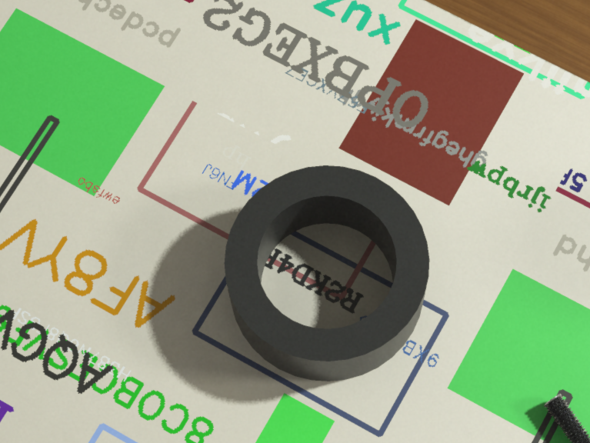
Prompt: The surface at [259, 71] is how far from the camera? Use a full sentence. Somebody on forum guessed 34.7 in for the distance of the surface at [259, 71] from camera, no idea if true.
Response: The camera depth at the surface at [259, 71] is 36.8 in.

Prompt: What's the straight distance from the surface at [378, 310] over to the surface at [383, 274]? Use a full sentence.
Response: The surface at [378, 310] and the surface at [383, 274] are 2.3 in apart.

